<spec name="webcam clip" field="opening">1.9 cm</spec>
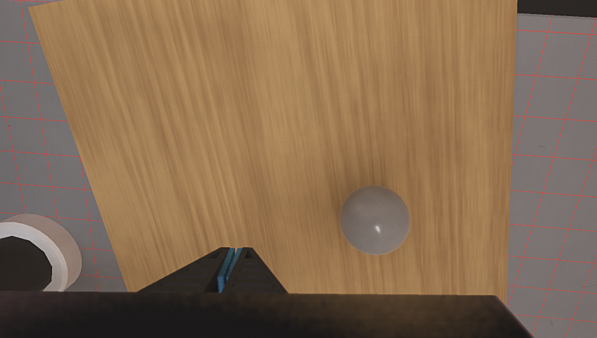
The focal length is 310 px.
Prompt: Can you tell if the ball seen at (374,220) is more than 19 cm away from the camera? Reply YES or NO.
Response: YES

